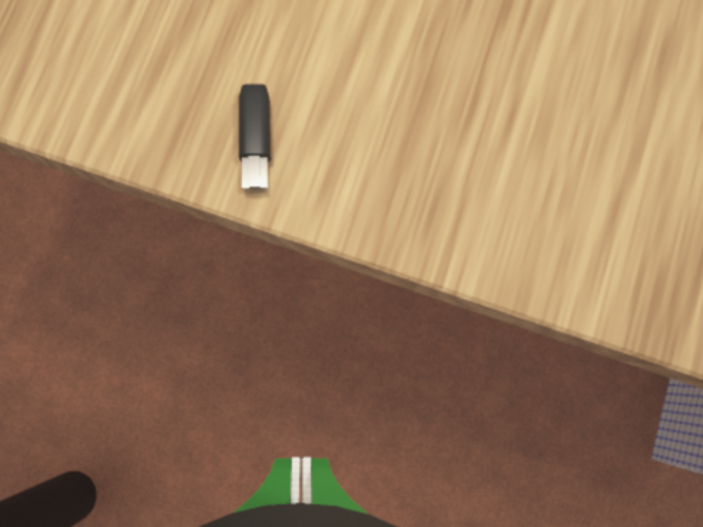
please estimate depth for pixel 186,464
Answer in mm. 1138 mm
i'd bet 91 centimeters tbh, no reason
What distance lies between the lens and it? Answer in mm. 1138 mm
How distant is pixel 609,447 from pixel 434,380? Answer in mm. 339 mm
